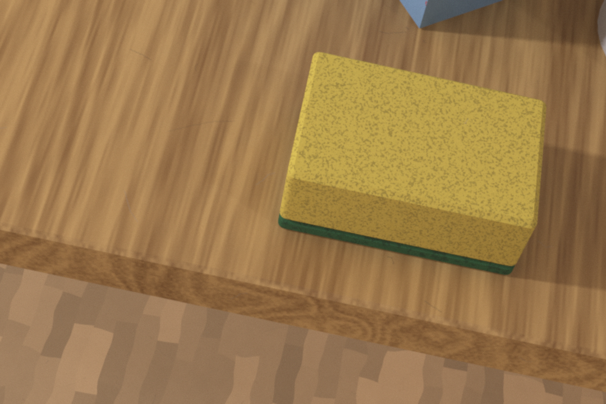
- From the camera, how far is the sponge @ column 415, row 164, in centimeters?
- Somewhere near 44.6cm.
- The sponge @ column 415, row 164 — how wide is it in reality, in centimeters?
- roughly 9.1cm
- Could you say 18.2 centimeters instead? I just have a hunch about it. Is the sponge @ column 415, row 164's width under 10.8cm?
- yes
